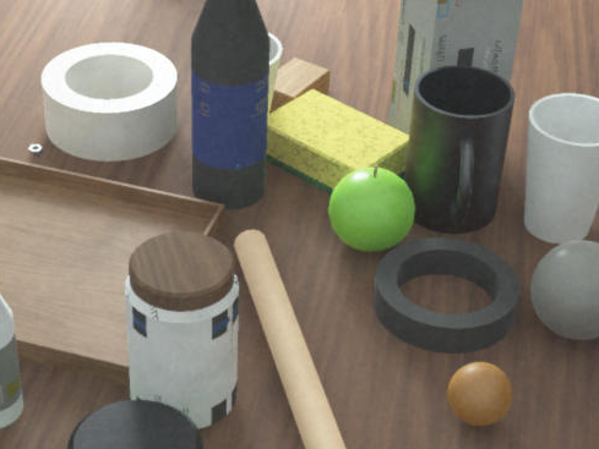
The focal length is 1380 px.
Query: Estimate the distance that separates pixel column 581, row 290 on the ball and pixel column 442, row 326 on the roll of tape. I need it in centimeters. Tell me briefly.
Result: Estimated: 9.8 centimetres.
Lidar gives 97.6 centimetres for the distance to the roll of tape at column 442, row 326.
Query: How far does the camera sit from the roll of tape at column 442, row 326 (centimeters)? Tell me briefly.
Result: Using the given value, 97.6 centimetres.
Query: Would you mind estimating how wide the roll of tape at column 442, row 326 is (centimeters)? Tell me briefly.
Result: 10.3 centimetres
